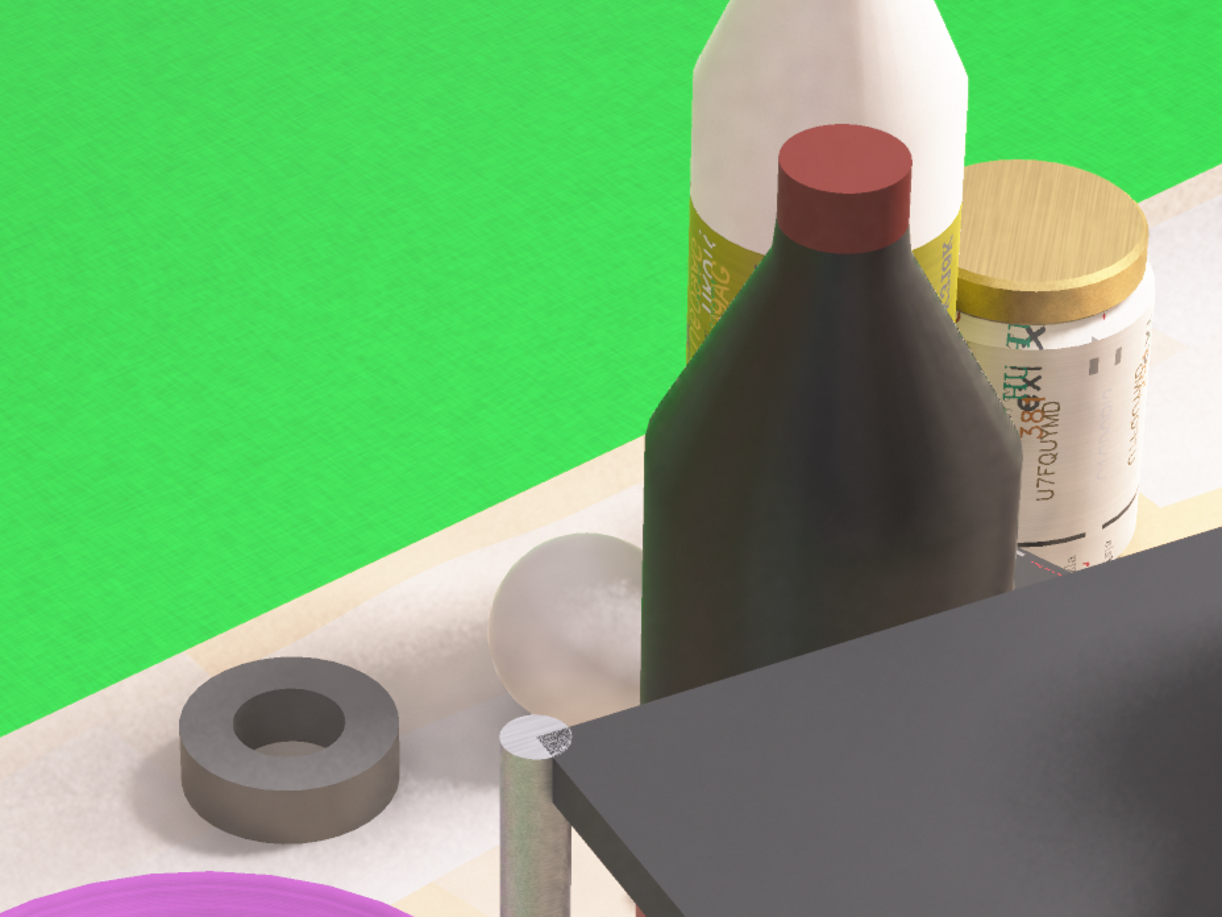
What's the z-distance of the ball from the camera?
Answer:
approx. 149 centimetres
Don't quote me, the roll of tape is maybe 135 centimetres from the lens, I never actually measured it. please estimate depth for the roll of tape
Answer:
approx. 147 centimetres
